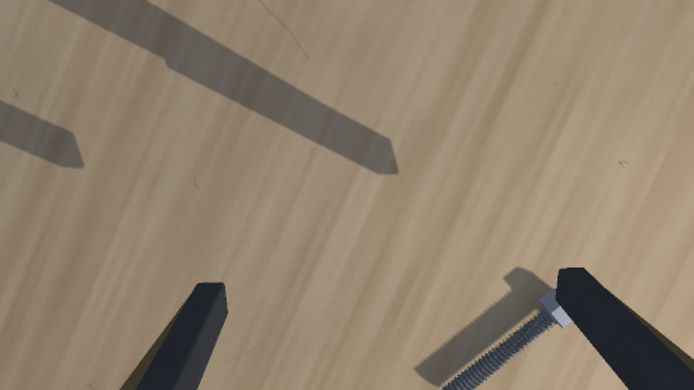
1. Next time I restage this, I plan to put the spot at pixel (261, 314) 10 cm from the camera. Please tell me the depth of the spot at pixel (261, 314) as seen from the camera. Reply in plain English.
Estimated at 14.1 cm.
